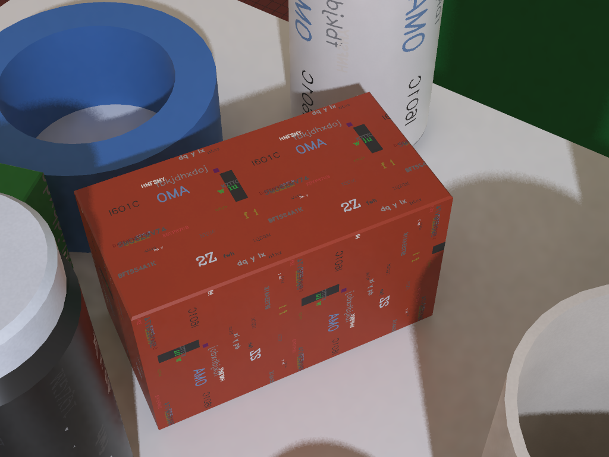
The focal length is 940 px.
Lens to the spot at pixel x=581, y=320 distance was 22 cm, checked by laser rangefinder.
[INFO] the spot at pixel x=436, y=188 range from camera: 28 cm
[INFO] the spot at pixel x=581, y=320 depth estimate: 22 cm
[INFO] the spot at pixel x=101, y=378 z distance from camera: 22.6 cm
